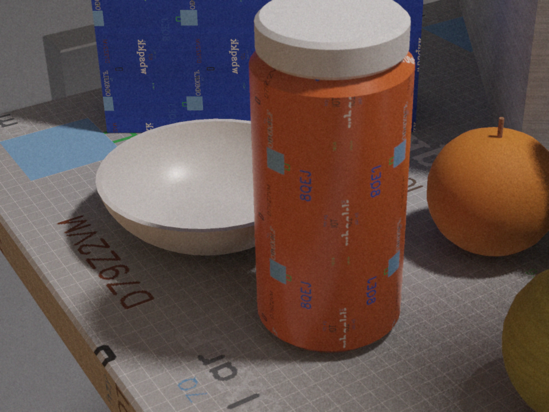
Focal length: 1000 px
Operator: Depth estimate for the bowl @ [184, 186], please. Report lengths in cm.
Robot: 55.9
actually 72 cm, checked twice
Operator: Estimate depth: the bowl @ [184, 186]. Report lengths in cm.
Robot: 72
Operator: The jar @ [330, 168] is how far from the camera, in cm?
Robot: 50
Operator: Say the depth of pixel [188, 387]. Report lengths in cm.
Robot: 55.1
